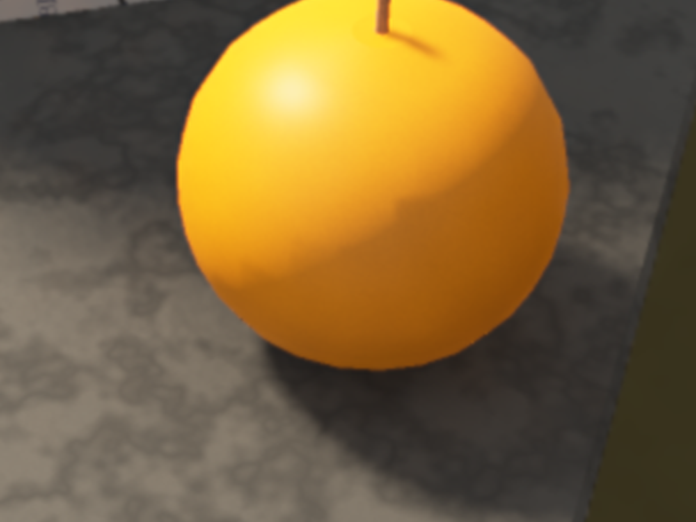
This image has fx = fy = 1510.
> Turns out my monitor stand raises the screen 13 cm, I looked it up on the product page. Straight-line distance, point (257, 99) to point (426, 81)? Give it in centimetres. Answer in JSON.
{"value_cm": 3}
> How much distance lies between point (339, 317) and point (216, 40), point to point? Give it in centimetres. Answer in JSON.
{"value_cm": 13.9}
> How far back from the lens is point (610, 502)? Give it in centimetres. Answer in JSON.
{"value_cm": 119.8}
